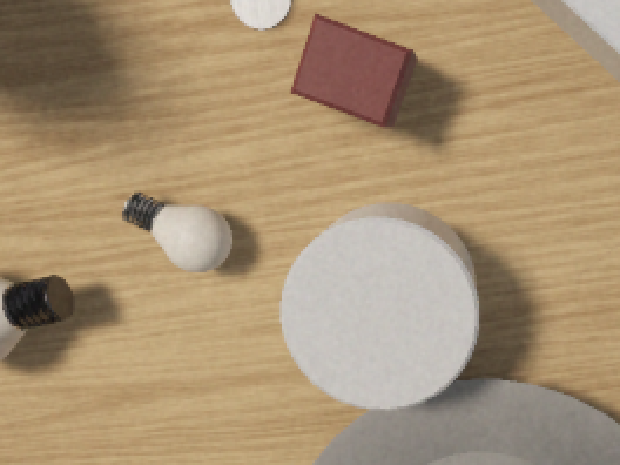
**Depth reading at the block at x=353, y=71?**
8.7 in

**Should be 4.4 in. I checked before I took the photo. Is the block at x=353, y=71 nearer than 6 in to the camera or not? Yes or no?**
yes

